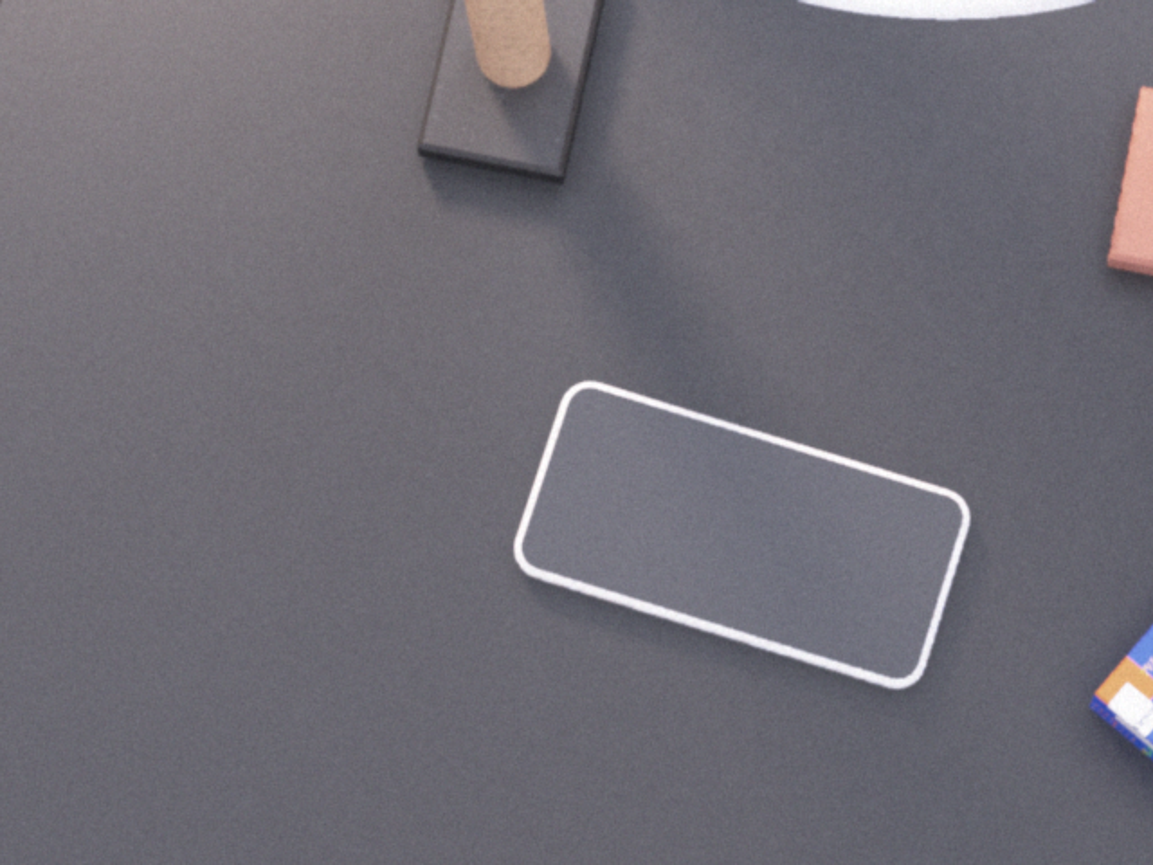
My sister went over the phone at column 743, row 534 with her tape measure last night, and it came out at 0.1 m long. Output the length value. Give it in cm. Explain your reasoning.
Real size = 10.0 cm (from the question)
There's nothing to calculate: the length is 10.0 cm.
